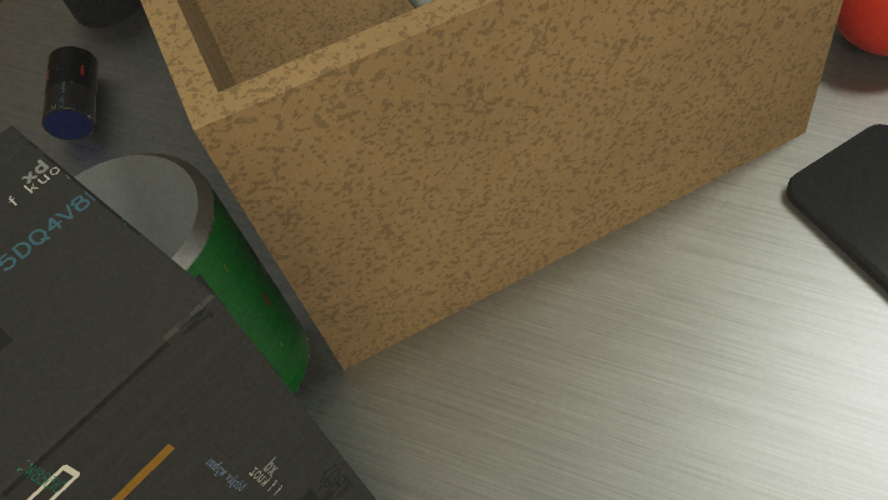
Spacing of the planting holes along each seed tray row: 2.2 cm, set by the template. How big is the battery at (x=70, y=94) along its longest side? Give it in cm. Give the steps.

Depth ~ 48.4 cm
Endpoints: (66, 139), (75, 46)
Apparent size = sqrt((75 - 66)**2 + (139 - 46)**2) = 93 px
Focal length ~ 860 px
Actual size = depth * apparent size / focal length = 48.4 * 93 / 860 = 5.2 cm
